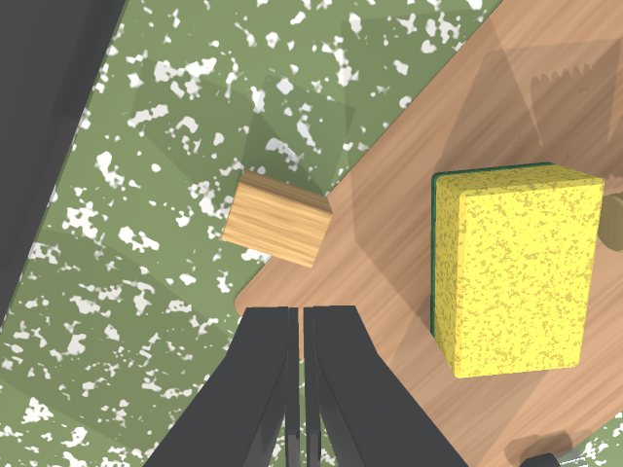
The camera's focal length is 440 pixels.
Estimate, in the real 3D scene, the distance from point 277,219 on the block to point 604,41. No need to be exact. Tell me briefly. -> 16 cm
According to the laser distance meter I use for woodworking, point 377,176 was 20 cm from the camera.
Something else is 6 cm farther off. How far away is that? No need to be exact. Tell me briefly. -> Going by the figure you gave, it's 26 cm.
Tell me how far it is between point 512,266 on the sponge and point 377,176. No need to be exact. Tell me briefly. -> 7 cm
